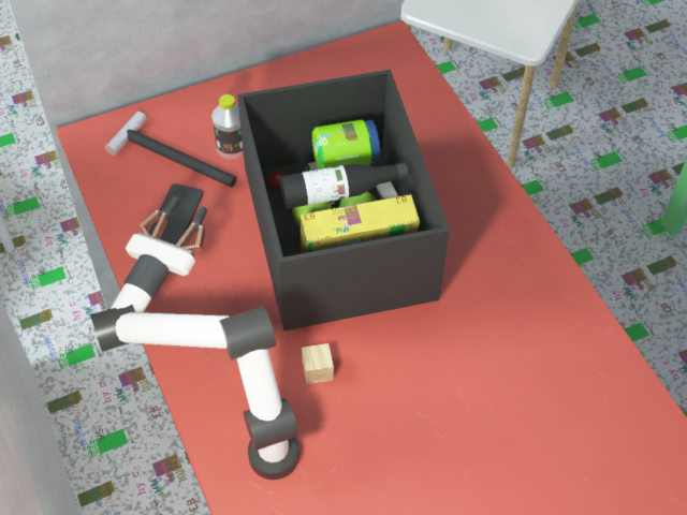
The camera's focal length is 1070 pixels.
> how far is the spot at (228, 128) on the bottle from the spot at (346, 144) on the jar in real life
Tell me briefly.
roughly 0.26 m
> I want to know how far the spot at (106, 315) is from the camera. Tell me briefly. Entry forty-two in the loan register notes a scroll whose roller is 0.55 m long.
The camera is 1.77 m from the spot at (106, 315).
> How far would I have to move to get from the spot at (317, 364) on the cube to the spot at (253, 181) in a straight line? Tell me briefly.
My estimate is 0.38 m.
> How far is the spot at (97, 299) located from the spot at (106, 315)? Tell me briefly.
Roughly 1.27 m in a straight line.
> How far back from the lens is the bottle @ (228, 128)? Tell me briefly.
Around 2.15 m.
